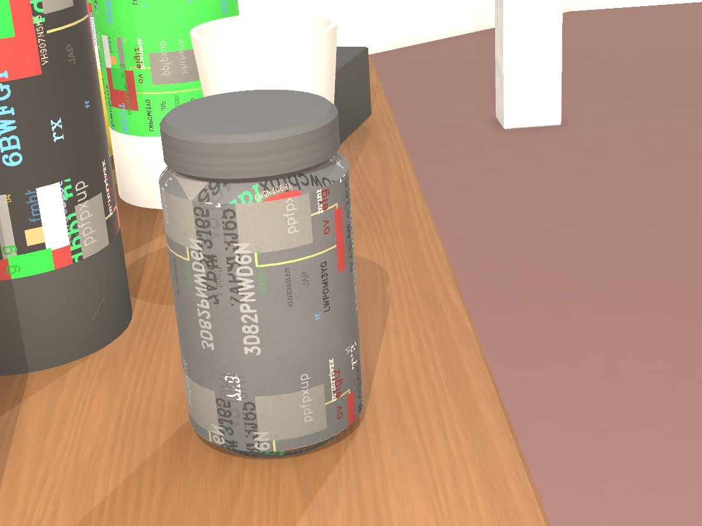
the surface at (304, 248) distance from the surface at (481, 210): 257 centimetres
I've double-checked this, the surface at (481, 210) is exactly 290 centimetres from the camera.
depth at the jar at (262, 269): 36 centimetres
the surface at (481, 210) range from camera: 290 centimetres
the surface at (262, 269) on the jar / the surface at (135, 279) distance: 19 centimetres
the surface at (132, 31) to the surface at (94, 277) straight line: 17 centimetres
